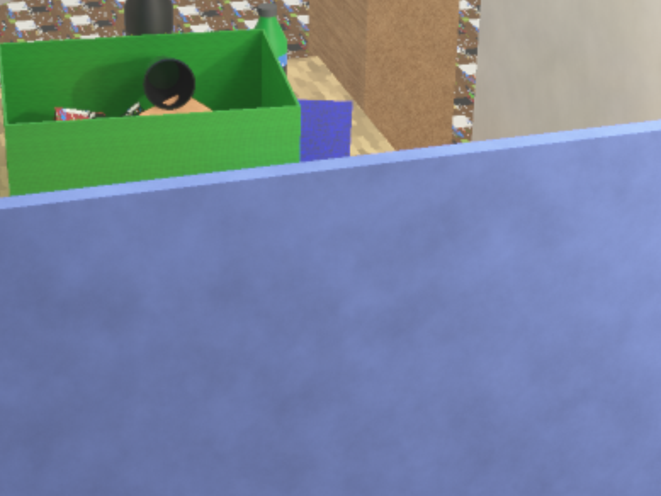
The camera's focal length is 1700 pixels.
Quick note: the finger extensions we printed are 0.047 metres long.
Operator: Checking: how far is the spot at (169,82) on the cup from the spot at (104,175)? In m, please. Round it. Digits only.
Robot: 0.3
